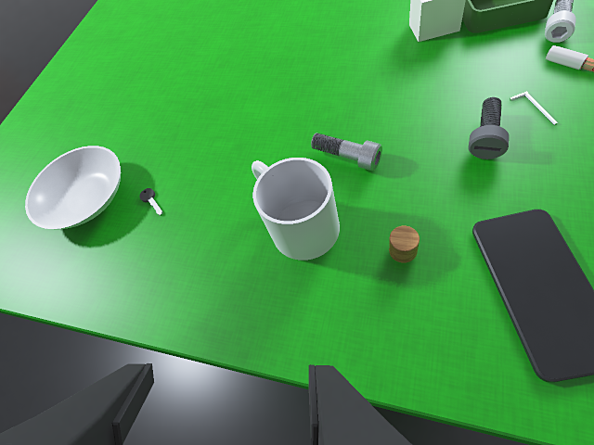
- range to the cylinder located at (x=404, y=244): 365 mm
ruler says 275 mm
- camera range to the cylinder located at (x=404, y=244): 275 mm
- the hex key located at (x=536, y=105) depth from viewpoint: 336 mm
